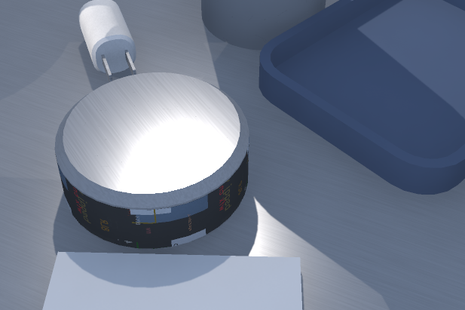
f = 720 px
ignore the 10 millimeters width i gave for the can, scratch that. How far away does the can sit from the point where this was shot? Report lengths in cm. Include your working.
True size ≈ 8.1 cm
Endpoints: (56, 161), (248, 161)
Size in the image = 248 - 56 = 192 px
Depth = focal length × true size / size in the image = 720 × 8.1 / 192 = 30.4 cm
